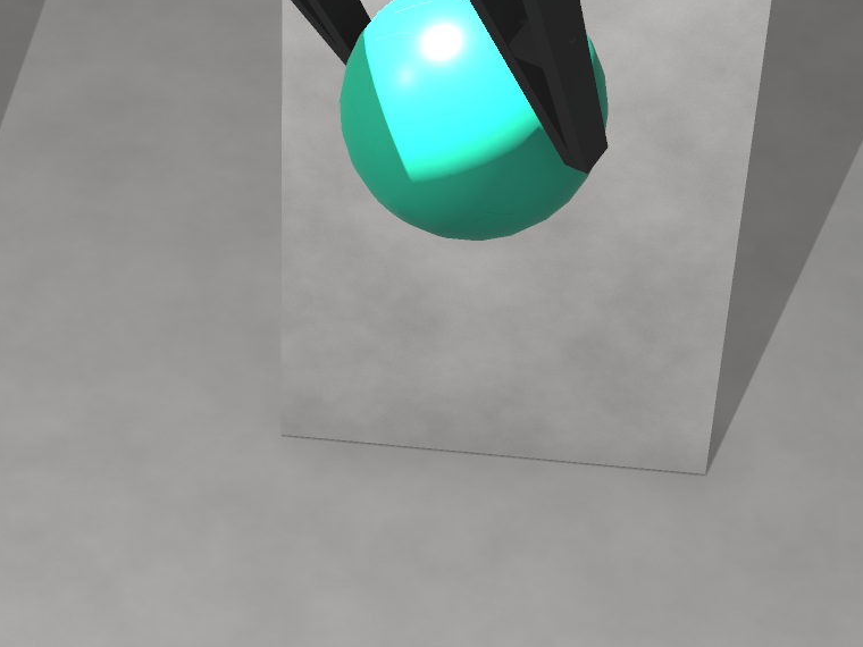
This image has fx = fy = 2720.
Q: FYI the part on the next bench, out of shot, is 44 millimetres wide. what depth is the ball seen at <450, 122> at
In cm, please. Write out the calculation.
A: Physical size ≈ 3.7 cm
Endpoints: (369, 22), (518, 231)
Size in pixels = sqrt((518 - 369)^2 + (231 - 22)^2) = 257 px
Depth = focal length * physical size / size in pixels = 2720 * 3.7 / 257 = 39.2 cm
